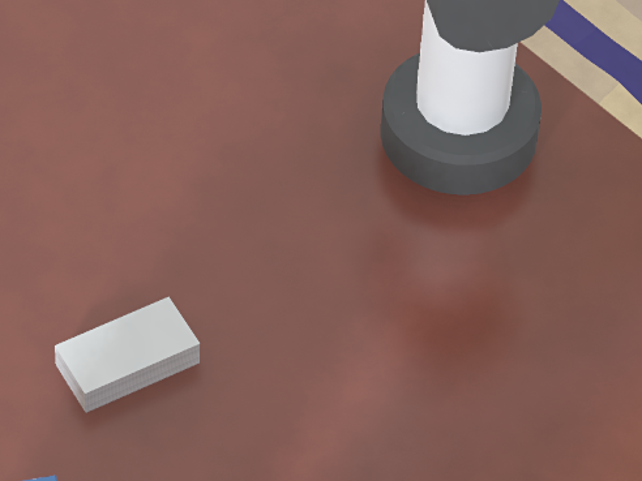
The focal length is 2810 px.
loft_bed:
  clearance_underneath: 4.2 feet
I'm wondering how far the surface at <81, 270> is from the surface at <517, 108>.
0.9 feet.
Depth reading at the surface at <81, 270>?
5.2 feet.
